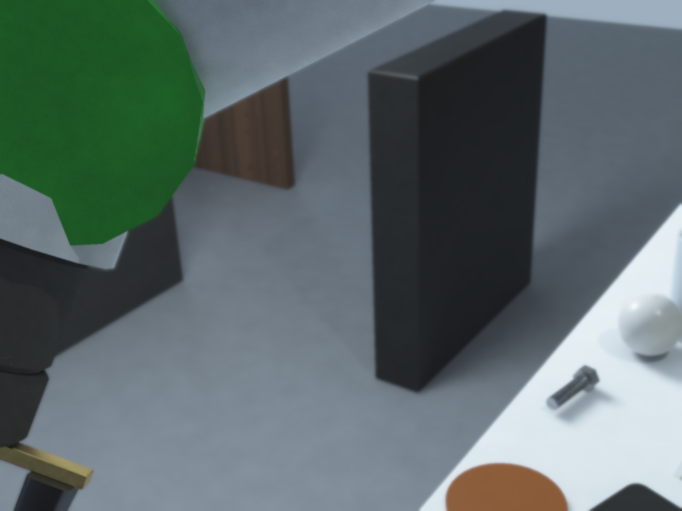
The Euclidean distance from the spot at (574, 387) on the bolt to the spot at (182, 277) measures 1.915 m.
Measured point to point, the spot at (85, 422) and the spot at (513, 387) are 0.945 m apart.
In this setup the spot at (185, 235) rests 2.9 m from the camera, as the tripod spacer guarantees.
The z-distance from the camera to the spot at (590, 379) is 0.797 m.
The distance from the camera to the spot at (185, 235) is 2.9 m.
